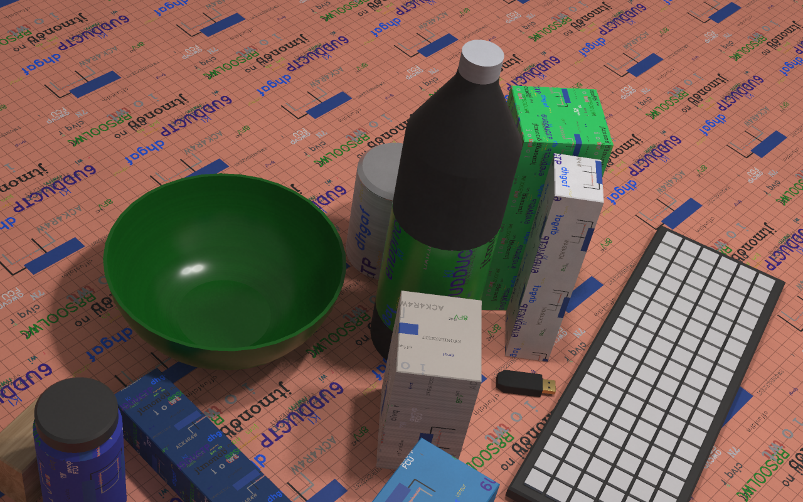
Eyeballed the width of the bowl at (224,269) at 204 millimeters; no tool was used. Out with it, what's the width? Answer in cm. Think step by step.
Depth ≈ 100.8 cm
Edge pixels: (104, 271), (345, 271)
Span in the image = 345 - 104 = 241 px
Focal length ≈ 1230 px
Actual span = depth × span in the image / focal length = 100.8 × 241 / 1230 = 19.8 cm
